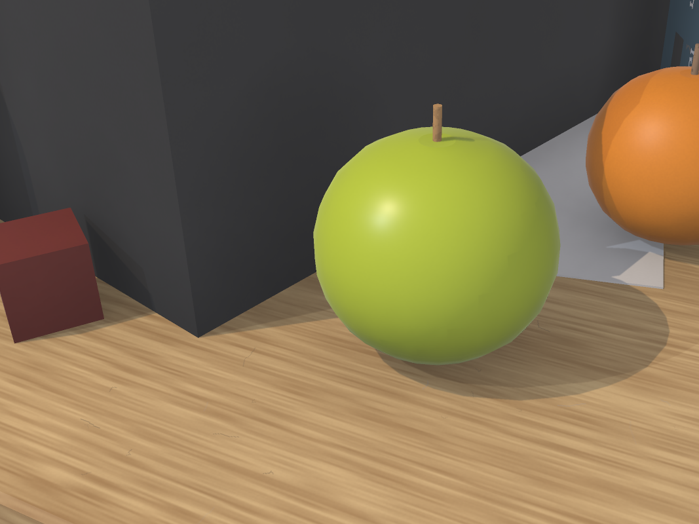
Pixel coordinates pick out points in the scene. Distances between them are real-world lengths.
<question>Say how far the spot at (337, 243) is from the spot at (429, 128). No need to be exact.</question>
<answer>2 inches</answer>
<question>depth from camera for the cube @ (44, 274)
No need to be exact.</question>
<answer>11 inches</answer>
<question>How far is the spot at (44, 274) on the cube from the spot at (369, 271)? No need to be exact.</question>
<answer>4 inches</answer>
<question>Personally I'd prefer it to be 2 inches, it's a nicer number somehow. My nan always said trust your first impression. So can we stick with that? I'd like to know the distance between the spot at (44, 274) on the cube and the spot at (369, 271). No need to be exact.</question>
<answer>4 inches</answer>
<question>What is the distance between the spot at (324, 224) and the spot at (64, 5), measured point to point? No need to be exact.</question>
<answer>4 inches</answer>
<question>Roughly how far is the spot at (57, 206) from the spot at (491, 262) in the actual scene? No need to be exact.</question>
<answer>7 inches</answer>
